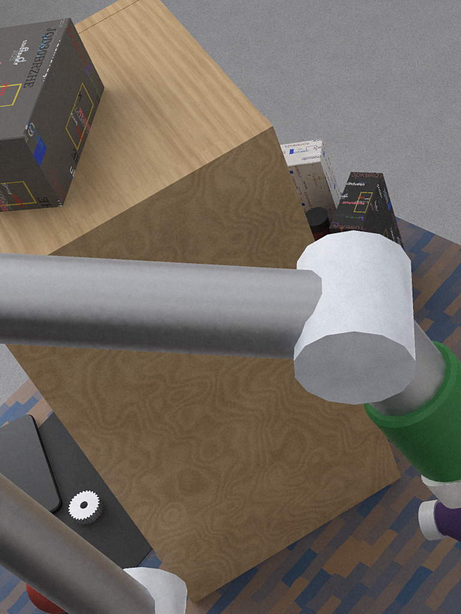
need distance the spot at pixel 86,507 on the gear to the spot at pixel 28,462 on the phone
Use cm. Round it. 12 centimetres
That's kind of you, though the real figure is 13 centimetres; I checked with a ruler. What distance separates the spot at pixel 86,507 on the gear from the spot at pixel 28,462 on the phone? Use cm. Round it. 13 centimetres
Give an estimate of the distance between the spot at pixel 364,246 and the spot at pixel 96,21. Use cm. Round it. 50 centimetres
